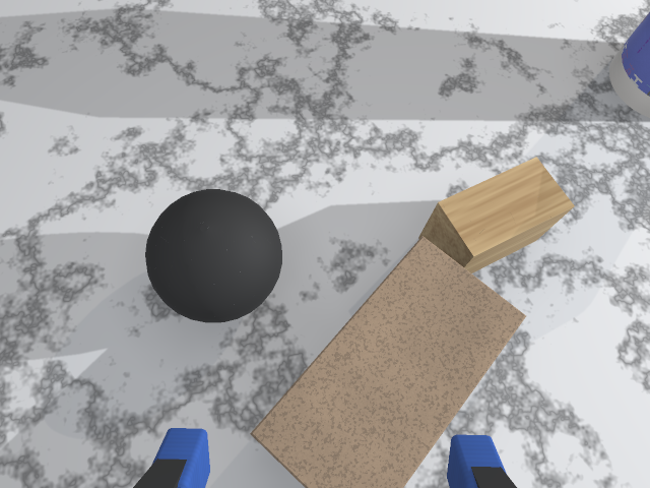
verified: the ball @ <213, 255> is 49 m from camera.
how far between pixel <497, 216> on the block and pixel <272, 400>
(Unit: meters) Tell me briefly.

Just about 0.148 m.

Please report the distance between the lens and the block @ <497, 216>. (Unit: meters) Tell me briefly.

0.252 m or so.

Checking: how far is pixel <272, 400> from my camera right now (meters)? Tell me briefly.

Roughly 0.256 m.

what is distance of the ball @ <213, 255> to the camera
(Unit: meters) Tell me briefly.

It looks closer to 0.216 m, so I'd double-check that 49 m.

